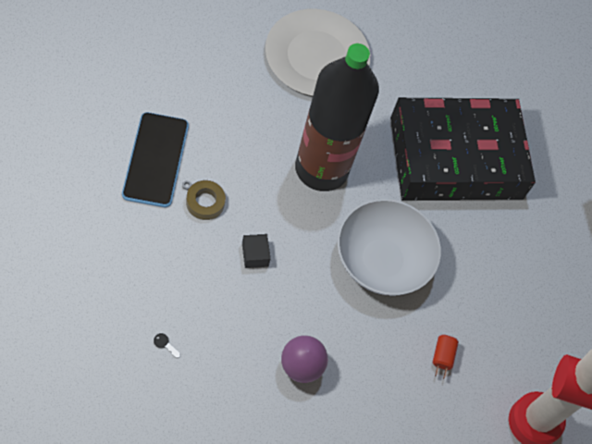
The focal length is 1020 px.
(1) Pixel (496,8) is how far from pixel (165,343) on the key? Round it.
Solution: The Euclidean distance from pixel (165,343) on the key to pixel (496,8) measures 3ft.
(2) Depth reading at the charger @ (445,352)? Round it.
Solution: Relative to the camera, the charger @ (445,352) sits at a depth of 5ft.
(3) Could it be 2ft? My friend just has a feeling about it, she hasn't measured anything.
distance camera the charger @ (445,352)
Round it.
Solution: The camera depth at the charger @ (445,352) is 5ft.
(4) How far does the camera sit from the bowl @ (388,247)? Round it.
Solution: The bowl @ (388,247) sits 5ft from the camera.
